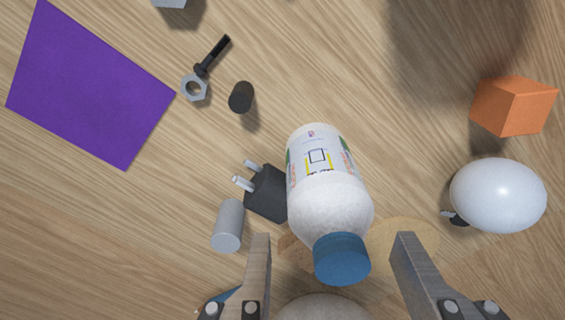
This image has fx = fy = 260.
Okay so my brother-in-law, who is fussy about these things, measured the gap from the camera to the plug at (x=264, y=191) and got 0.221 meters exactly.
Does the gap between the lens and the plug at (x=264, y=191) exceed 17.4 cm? yes
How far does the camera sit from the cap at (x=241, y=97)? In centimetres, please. 18.7 cm
